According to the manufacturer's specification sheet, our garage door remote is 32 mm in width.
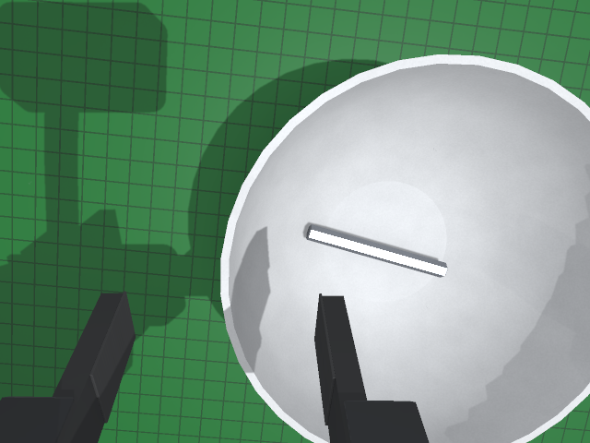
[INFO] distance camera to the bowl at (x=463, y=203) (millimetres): 223
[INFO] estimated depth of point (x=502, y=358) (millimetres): 209
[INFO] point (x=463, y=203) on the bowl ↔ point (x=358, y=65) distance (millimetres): 86
